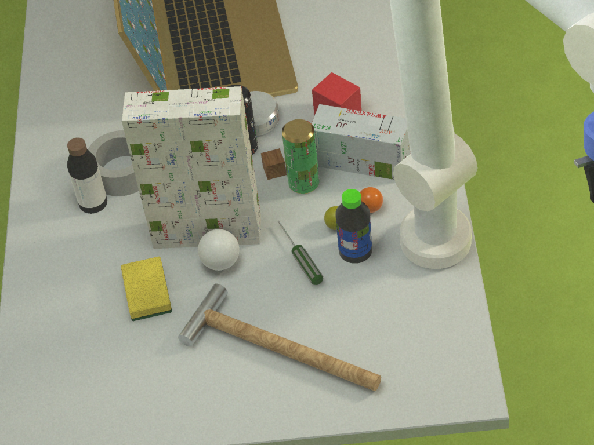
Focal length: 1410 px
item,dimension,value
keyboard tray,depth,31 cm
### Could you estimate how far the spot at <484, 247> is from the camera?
309 cm.

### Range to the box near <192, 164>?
216 cm.

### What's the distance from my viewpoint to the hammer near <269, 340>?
216 cm.

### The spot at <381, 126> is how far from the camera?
234 cm.

